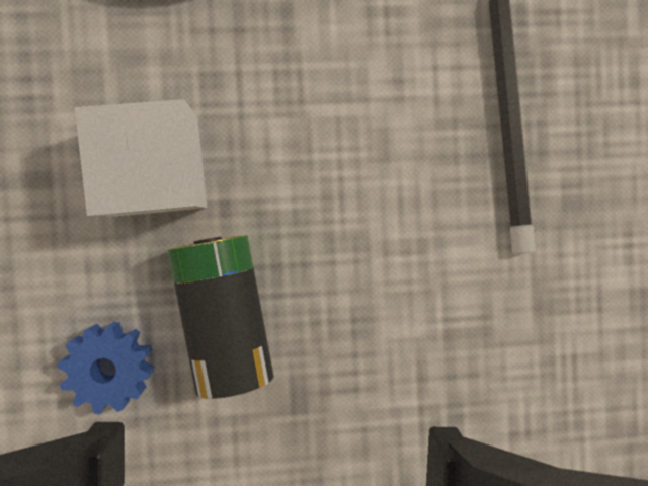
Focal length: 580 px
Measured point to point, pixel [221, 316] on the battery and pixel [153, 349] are 5 centimeters apart.
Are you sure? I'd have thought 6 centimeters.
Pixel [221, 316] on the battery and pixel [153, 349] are 5 centimeters apart.
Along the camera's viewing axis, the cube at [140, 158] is 21 centimeters out.
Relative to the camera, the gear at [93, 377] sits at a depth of 24 centimeters.
